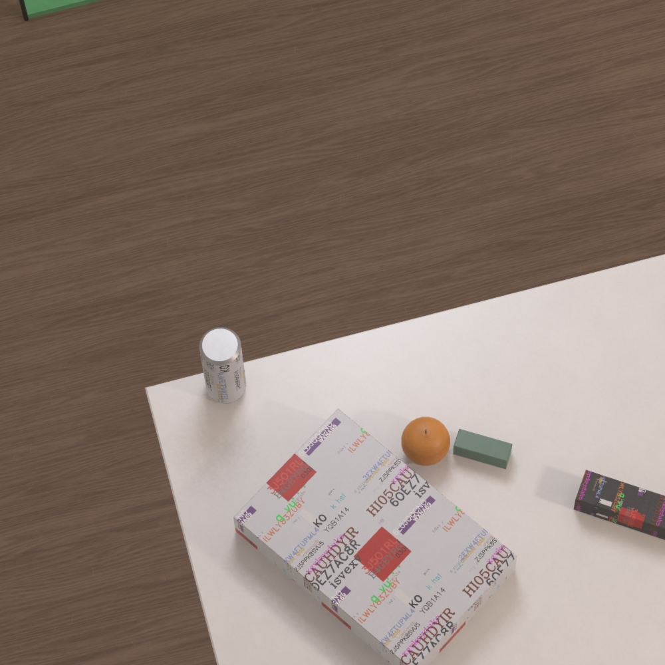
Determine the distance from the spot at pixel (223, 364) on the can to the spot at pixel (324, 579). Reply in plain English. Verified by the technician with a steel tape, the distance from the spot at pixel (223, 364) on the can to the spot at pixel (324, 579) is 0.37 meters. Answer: From what you told me, 0.37 meters.
